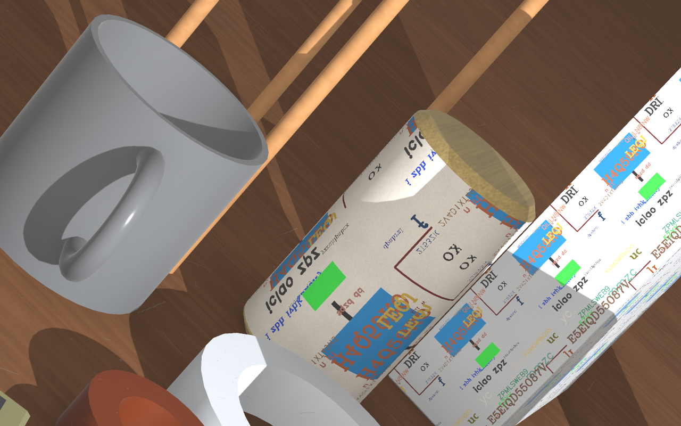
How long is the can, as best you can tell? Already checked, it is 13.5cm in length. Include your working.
Real size = 13.5 cm (as stated)
So the length is 13.5 cm.
